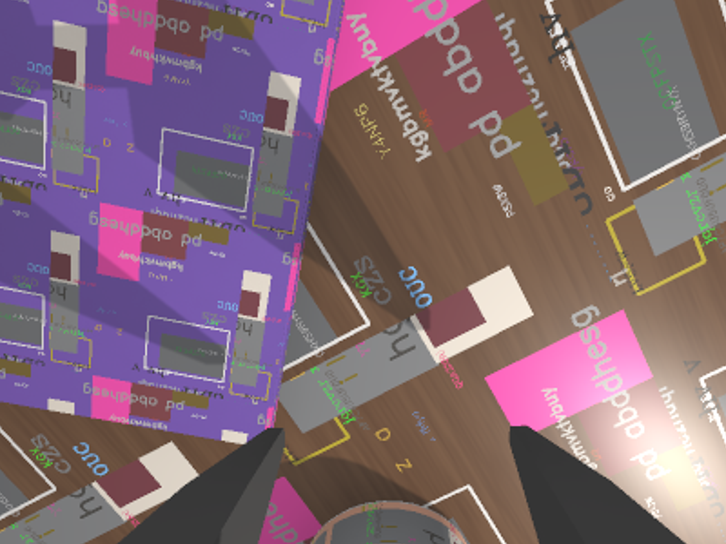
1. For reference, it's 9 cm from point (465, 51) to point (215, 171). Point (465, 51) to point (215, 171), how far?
9 cm.
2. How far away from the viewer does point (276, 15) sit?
14 cm.
